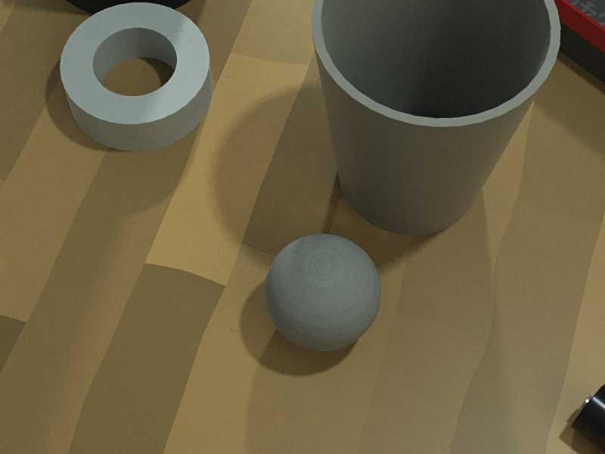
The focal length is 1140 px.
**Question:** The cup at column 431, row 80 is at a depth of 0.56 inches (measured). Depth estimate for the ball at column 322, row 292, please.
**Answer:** about 14.4 inches

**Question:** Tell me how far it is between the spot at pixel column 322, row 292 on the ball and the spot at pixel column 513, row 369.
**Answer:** about 3.1 inches

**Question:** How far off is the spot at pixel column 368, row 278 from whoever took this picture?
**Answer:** about 14.7 inches

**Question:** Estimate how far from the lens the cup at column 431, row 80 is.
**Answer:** That 0.56 inches doesn't fit this picture. I'd estimate 16.6 inches.

